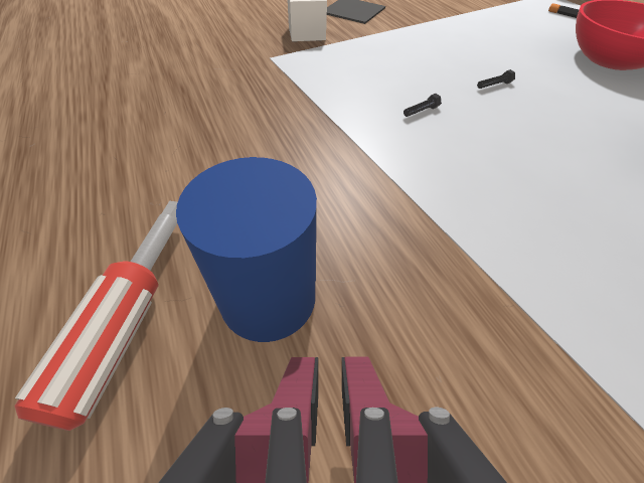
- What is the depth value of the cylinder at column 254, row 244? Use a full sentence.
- The depth at the cylinder at column 254, row 244 is 10.2 cm.
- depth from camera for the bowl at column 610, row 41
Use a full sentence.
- The depth of the bowl at column 610, row 41 is 28.6 cm.
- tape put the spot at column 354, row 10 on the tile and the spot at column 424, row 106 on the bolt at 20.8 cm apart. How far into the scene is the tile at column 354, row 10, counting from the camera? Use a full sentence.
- The camera is separated from the tile at column 354, row 10 by 38.6 cm.
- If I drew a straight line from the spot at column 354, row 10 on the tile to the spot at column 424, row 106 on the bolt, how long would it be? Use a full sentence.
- The segment joining the spot at column 354, row 10 on the tile and the spot at column 424, row 106 on the bolt has a length of 20.8 cm.
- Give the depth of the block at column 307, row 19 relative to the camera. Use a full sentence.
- The depth of the block at column 307, row 19 is 32.4 cm.
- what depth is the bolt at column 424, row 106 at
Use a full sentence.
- The camera sees the bolt at column 424, row 106 at a depth of 25.8 cm.
